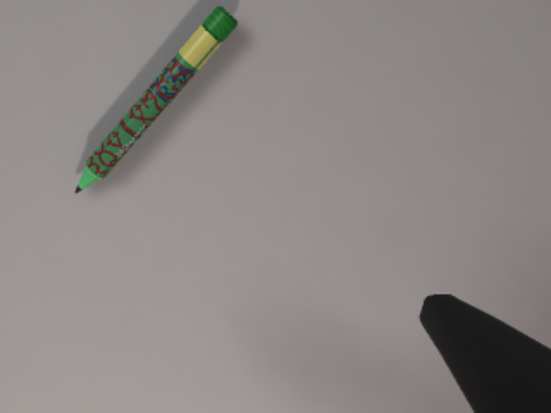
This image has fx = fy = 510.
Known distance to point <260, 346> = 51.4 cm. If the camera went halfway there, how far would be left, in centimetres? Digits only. 25.7
